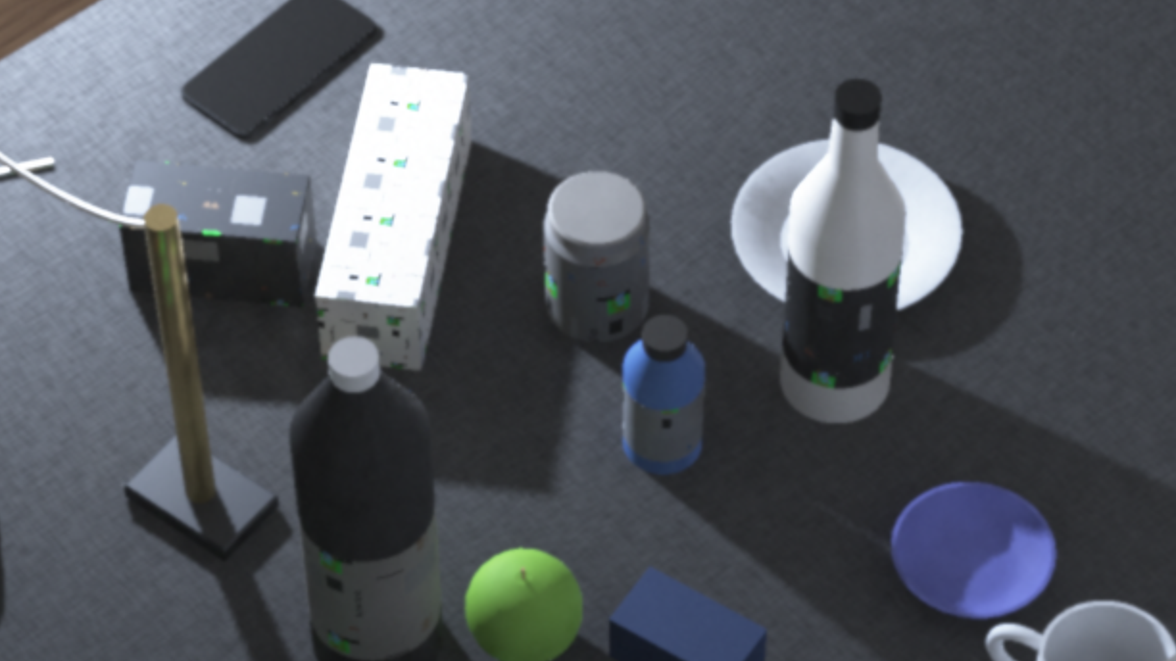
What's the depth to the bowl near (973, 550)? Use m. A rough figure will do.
2.6 m or so.

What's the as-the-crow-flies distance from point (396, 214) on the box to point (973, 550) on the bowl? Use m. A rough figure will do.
Looks like 0.5 m.

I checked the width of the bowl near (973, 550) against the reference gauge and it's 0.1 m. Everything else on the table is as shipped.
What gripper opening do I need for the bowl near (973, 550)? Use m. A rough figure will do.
No need to estimate: it's 0.1 m.

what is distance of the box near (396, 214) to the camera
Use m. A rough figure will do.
Depth: 2.5 m.

